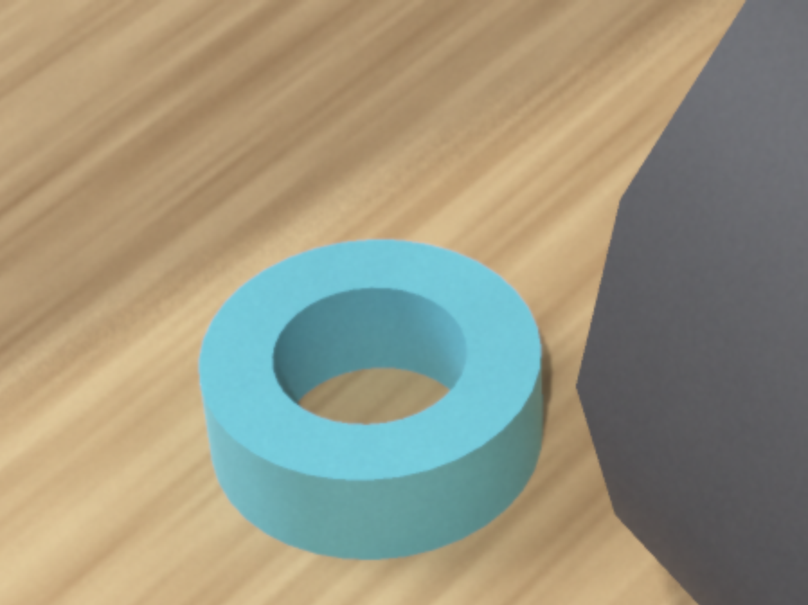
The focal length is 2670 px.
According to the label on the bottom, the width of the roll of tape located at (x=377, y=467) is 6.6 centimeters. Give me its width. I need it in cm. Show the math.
Physical size = 6.6 cm (your figure)
No estimate is needed, so the answer is 6.6 cm.
